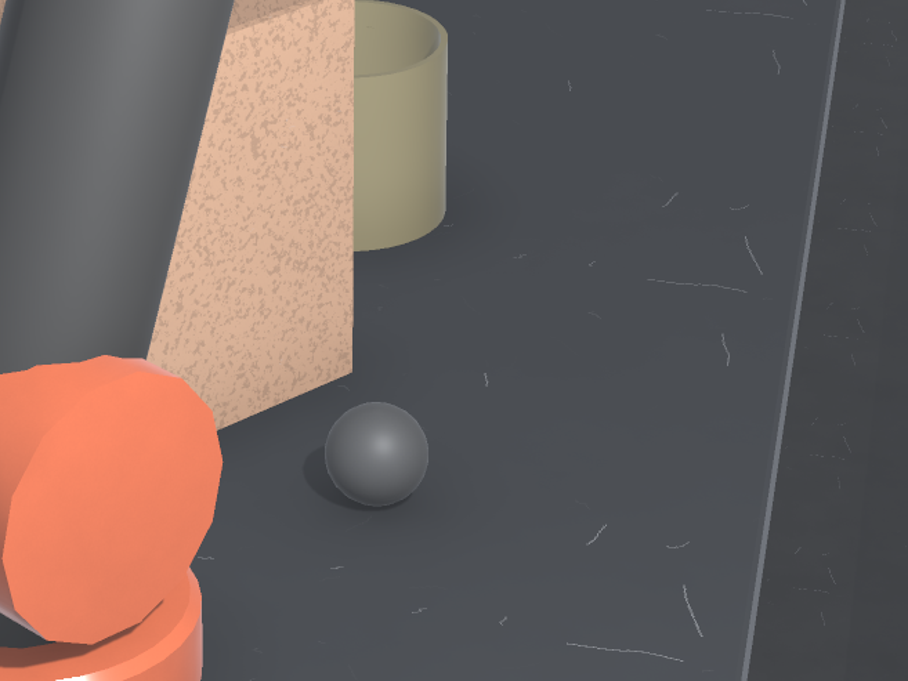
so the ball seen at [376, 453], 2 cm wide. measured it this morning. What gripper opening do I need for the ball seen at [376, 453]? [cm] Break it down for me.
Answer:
True size: about 2.0 cm (as stated)
No estimate is needed, so the answer is 2.0 cm.
